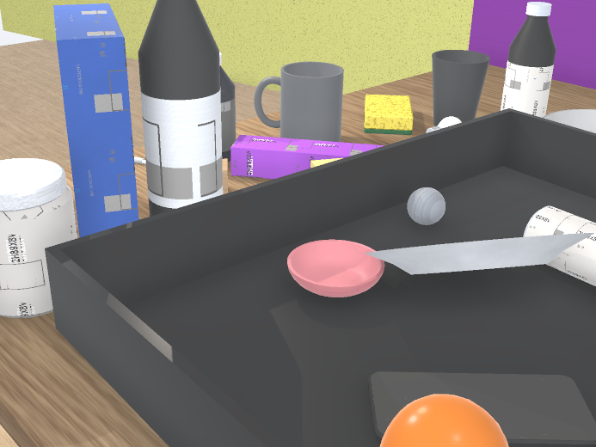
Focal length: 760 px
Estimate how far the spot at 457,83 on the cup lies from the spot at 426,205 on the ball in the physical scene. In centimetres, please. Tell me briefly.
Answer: I'd say 33 centimetres.
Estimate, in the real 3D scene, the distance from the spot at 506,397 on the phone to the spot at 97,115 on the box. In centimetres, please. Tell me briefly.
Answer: Straight line: 41 centimetres.
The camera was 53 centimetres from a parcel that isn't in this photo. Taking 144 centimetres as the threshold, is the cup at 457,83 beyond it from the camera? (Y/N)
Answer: N
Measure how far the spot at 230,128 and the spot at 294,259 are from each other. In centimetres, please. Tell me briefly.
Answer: Somewhere around 31 centimetres.
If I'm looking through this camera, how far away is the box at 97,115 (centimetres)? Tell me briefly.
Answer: I'd estimate 66 centimetres.
